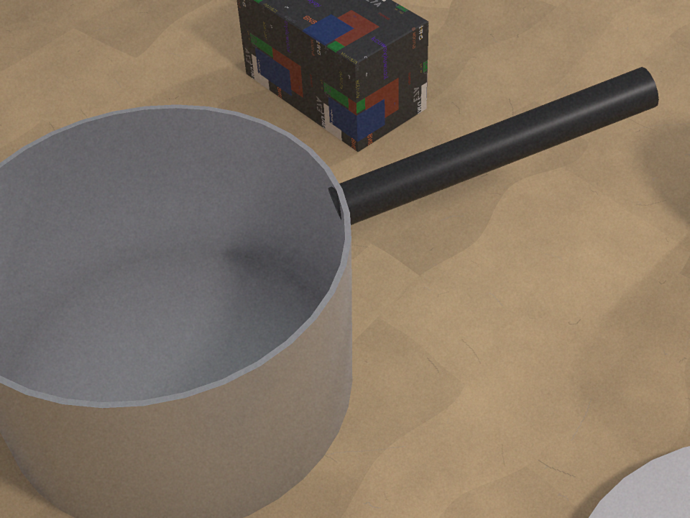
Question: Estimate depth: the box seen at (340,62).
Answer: About 68 cm.

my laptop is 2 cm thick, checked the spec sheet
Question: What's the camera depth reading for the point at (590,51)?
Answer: About 79.1 cm.

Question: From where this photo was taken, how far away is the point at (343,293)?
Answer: About 50.5 cm.

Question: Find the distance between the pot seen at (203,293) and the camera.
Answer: About 63.6 cm.

